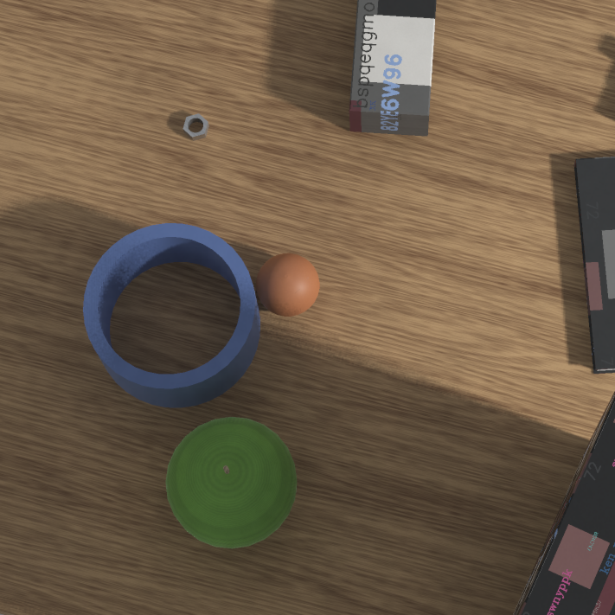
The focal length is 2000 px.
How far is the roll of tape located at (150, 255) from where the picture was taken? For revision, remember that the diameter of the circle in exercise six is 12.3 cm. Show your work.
Actual size ≈ 9.0 cm
Endpoints: (99, 355), (248, 274)
Size in pixels = √((248 − 99)² + (355 − 274)²) = 170 px
Distance from the camera = focal length × actual size / size in pixels = 2000 × 9.0 / 170 = 105.9 cm
